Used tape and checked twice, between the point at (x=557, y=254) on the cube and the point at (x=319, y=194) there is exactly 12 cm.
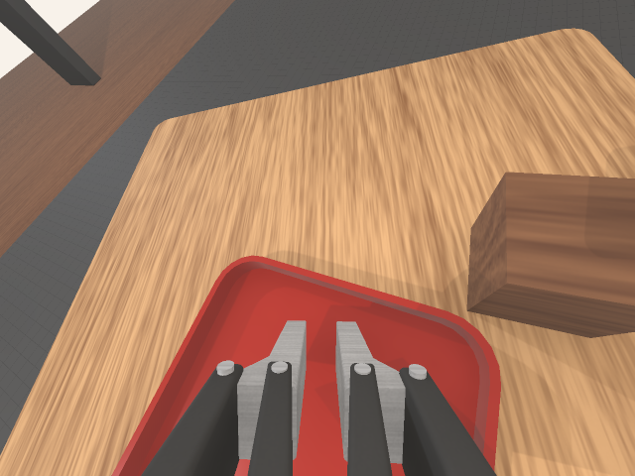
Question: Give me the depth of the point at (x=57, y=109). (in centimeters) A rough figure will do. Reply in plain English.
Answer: The range from the camera to the point at (x=57, y=109) is 201 cm.

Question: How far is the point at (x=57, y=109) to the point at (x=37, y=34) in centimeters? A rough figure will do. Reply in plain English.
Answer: The Euclidean distance from the point at (x=57, y=109) to the point at (x=37, y=34) measures 49 cm.

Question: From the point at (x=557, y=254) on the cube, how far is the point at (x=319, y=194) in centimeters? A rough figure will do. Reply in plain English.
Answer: A straight line from the point at (x=557, y=254) on the cube to the point at (x=319, y=194) would be 12 cm long.

